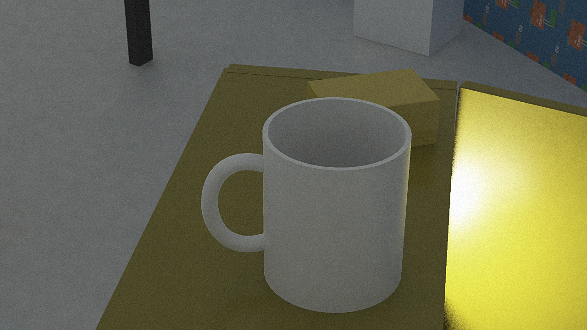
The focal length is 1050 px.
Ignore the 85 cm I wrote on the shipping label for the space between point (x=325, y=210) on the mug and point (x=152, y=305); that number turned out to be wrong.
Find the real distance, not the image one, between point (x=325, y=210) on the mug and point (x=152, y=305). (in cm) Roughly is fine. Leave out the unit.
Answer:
12
